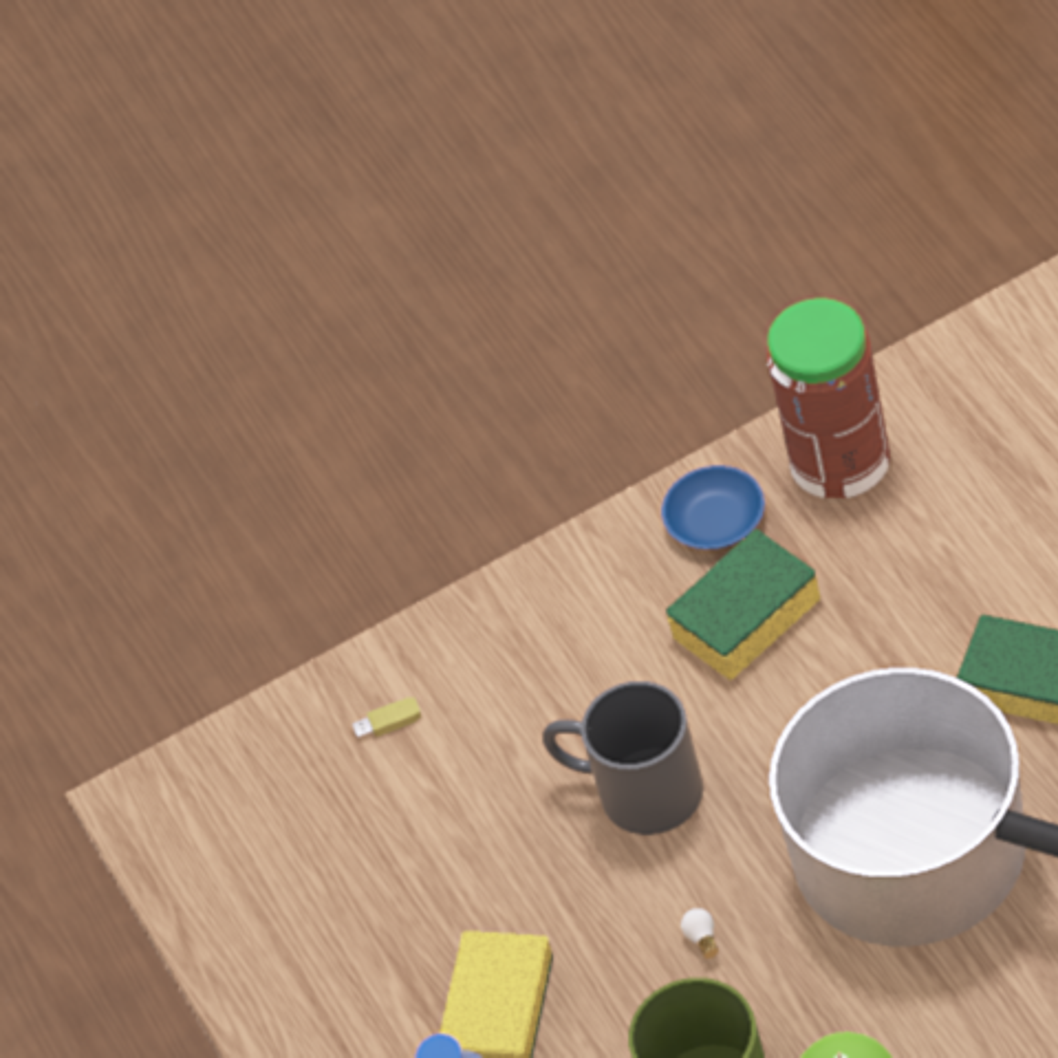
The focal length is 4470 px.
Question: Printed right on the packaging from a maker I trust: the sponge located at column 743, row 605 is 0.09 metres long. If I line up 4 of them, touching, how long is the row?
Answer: 0.36 metres

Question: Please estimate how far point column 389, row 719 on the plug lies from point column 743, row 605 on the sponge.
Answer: 0.24 metres

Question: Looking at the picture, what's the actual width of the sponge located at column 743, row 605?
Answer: 0.06 metres

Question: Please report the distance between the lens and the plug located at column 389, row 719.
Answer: 2.83 metres

